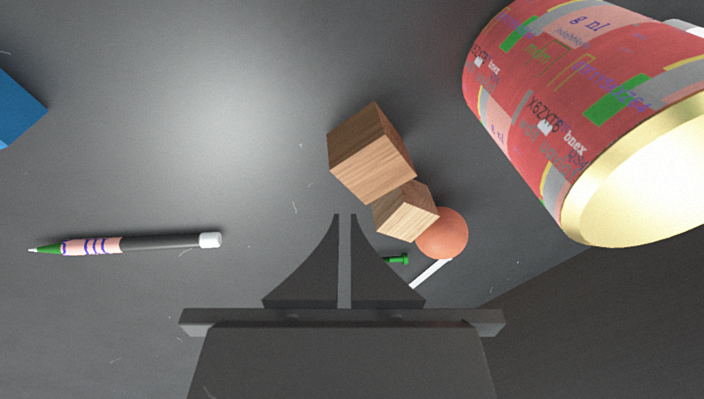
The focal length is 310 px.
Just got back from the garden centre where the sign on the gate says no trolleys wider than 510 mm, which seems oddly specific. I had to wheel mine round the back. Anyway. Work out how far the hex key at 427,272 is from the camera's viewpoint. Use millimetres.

327

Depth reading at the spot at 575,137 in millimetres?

104

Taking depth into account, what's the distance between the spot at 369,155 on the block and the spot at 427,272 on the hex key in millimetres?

198

